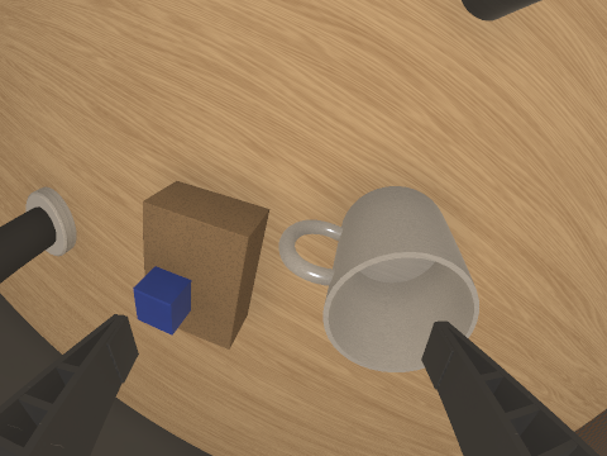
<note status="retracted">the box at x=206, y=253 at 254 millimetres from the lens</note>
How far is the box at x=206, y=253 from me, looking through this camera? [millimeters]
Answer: 221 millimetres
